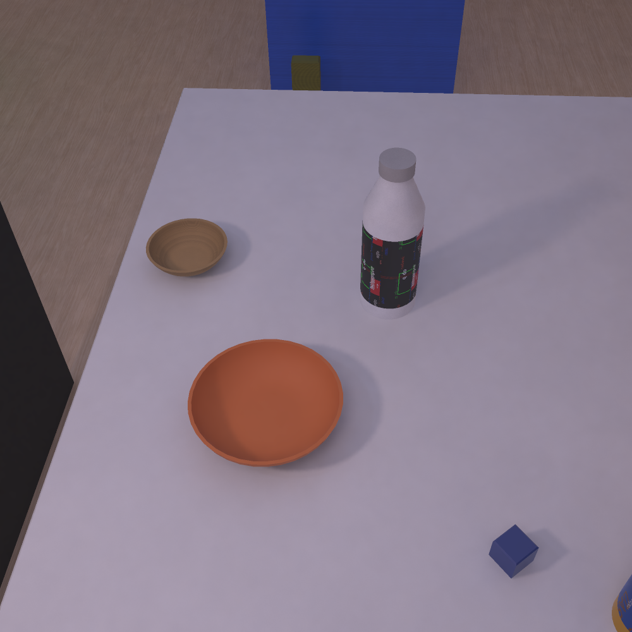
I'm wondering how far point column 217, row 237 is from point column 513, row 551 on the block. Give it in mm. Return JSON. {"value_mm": 422}
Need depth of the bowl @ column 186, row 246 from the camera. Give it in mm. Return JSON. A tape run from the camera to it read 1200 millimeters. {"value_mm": 1200}
